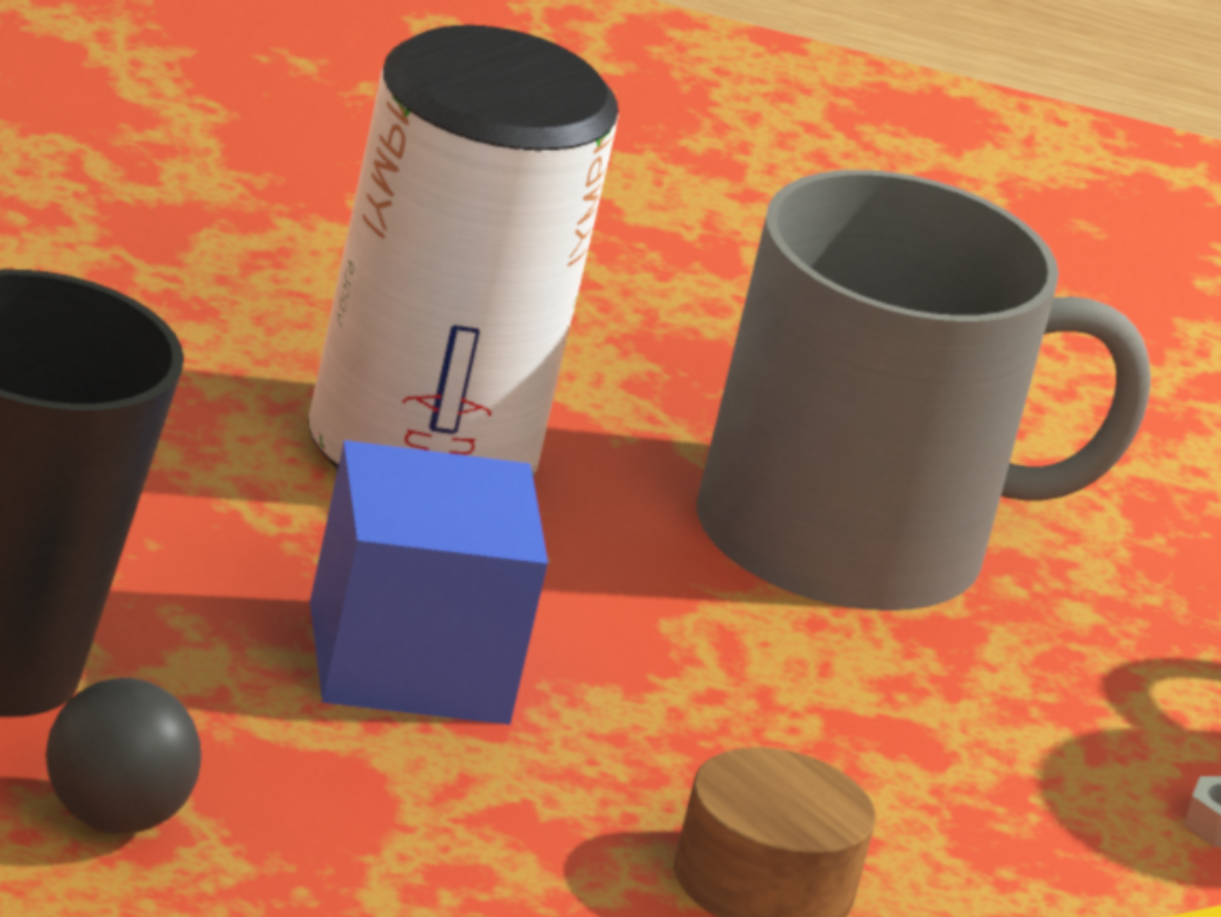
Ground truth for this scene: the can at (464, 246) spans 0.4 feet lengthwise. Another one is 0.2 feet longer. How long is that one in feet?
That would be 0.6 feet.
